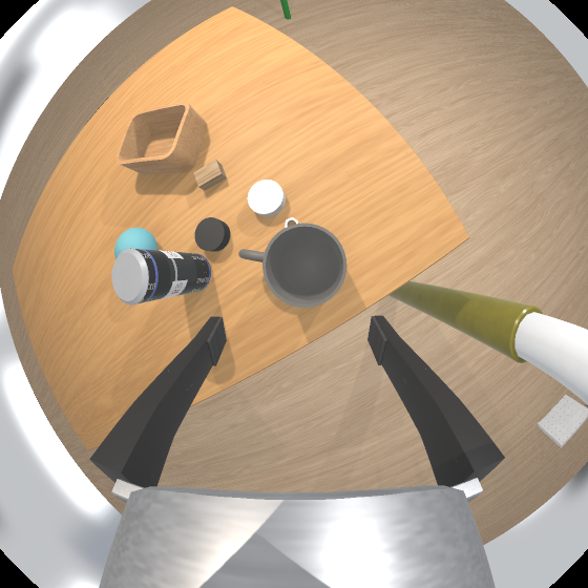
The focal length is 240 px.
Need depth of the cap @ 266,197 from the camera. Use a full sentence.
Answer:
In camera coordinates, the cap @ 266,197 has a depth of 276 mm.
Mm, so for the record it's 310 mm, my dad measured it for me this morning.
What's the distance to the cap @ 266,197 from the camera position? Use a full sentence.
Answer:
Along the camera's viewing axis, the cap @ 266,197 is 310 mm out.
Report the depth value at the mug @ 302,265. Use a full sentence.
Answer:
Relative to the camera, the mug @ 302,265 sits at a depth of 328 mm.
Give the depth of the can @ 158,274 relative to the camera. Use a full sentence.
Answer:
The camera is separated from the can @ 158,274 by 225 mm.
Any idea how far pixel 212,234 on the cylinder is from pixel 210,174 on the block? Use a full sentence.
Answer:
Between pixel 212,234 on the cylinder and pixel 210,174 on the block, the distance is 94 mm.
